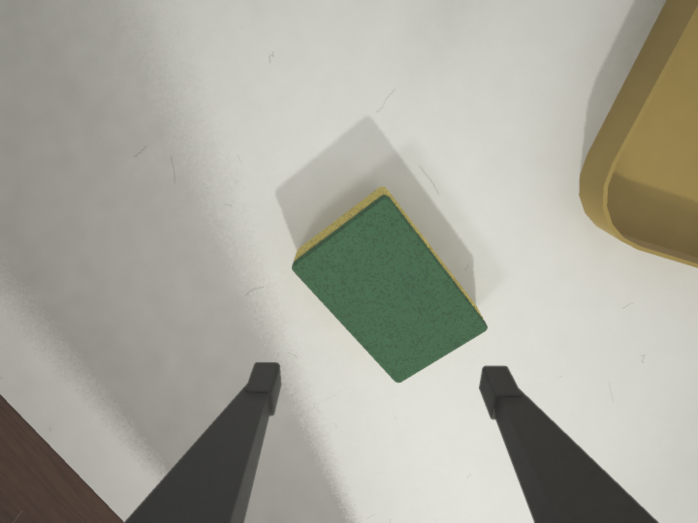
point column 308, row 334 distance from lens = 10.8 in
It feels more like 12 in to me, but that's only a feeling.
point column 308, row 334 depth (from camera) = 10.8 in
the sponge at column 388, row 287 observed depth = 9.1 in
